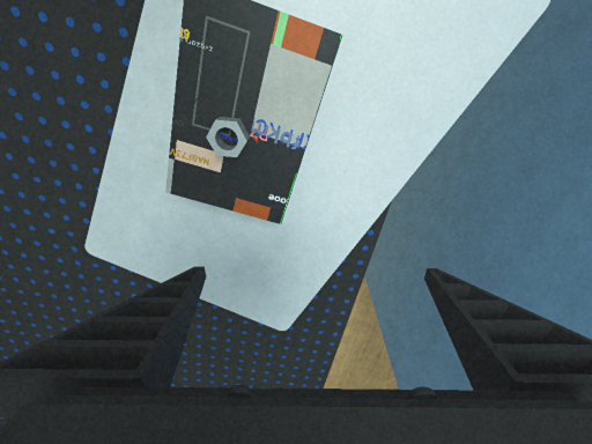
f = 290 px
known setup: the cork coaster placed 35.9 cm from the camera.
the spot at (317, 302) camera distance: 41.6 cm
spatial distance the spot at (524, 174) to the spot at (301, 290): 50.6 cm
